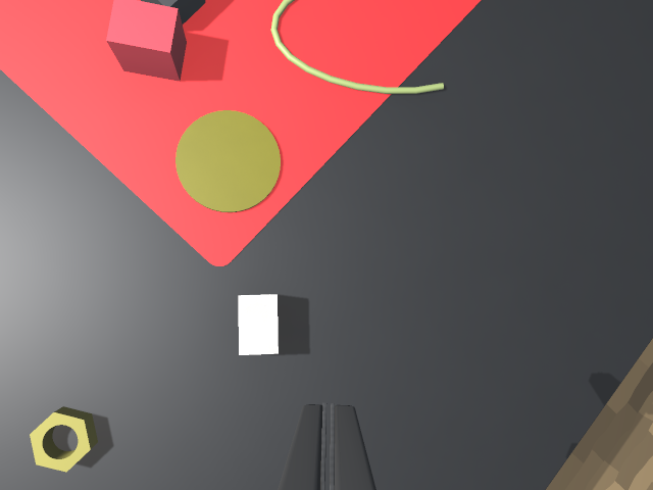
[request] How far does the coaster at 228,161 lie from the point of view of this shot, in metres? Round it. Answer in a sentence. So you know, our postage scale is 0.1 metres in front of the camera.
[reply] The depth at the coaster at 228,161 is 0.44 metres.
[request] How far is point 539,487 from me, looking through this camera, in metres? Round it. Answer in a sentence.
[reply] Relative to the camera, point 539,487 sits at a depth of 0.46 metres.
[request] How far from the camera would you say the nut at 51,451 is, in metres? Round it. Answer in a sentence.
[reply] In camera coordinates, the nut at 51,451 has a depth of 0.4 metres.
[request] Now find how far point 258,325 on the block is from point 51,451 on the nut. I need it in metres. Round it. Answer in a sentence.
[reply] The direct distance between point 51,451 on the nut and point 258,325 on the block works out to 0.18 metres.
